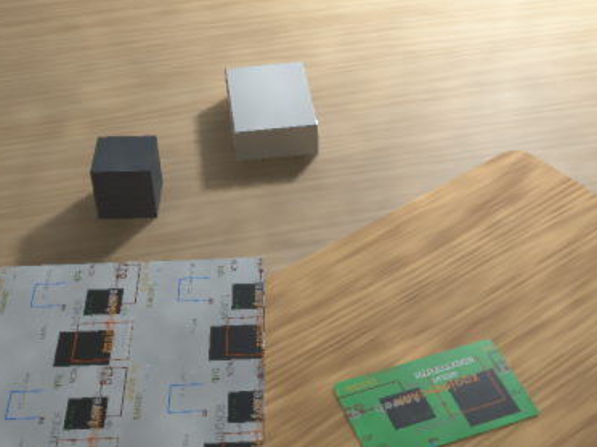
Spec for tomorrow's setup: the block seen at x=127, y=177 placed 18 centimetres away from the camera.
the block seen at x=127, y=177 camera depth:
64.8 centimetres
